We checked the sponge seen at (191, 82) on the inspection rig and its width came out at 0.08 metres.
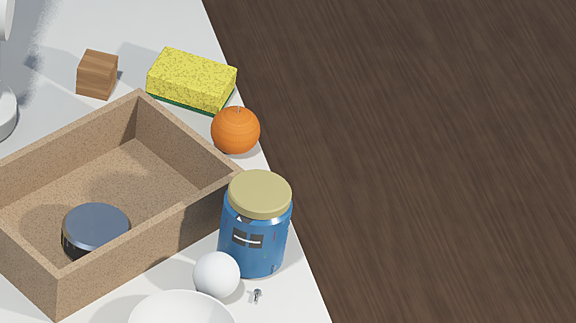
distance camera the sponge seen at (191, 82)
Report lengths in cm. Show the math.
Real size = 8.0 cm (as stated)
Opposite edges: (182, 107), (199, 55)
Size in the image = √((199 − 182)² + (107 − 55)²) = 55 px
Focal length ≈ 1830 px
Depth = focal length × real size ÷ size in the image = 1830 × 8.0 ÷ 55 = 266.2 cm
